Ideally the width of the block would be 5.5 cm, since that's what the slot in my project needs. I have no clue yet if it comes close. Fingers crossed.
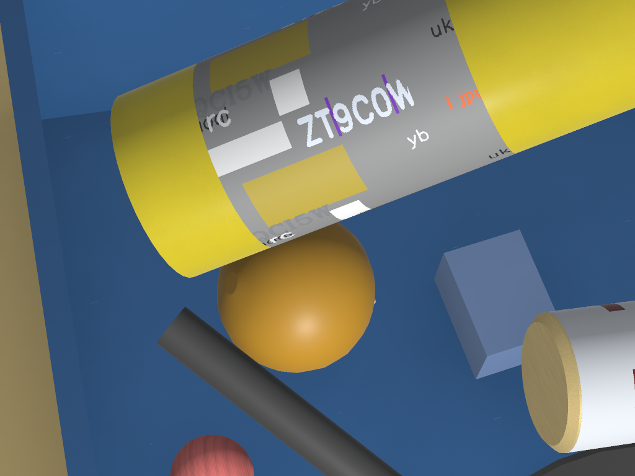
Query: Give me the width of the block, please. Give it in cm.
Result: Approximately 5.1 centimetres
